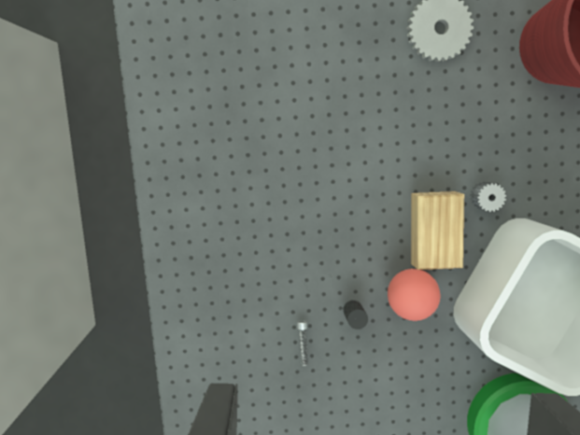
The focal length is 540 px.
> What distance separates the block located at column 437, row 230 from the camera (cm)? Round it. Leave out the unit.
45
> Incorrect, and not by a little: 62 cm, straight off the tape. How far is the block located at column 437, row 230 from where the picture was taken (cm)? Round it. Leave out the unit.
62
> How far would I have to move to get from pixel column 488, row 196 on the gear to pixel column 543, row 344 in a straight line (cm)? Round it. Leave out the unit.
21
